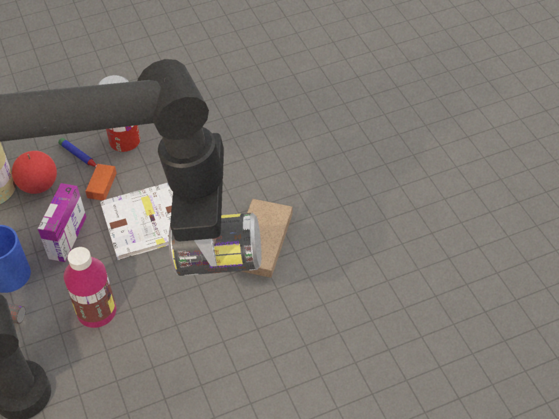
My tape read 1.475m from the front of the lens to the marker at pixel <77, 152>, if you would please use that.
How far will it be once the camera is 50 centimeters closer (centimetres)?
97.5
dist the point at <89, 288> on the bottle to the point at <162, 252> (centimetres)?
18.2
